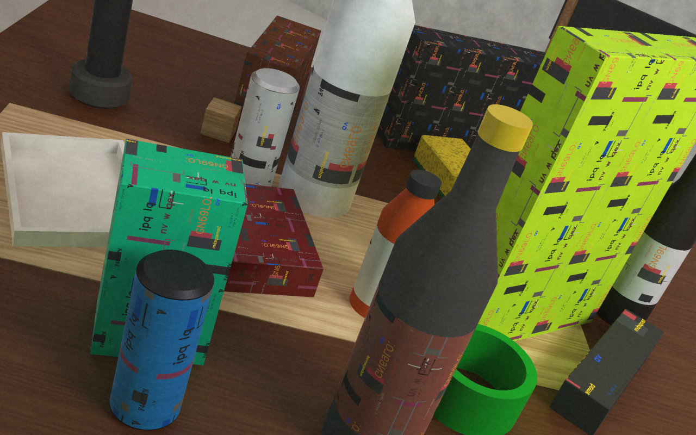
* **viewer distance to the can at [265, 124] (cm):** 88.4
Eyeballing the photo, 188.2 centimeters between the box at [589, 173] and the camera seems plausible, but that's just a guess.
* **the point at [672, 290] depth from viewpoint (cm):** 103.9
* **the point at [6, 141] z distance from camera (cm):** 84.5
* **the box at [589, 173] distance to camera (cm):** 73
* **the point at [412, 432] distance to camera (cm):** 61.6
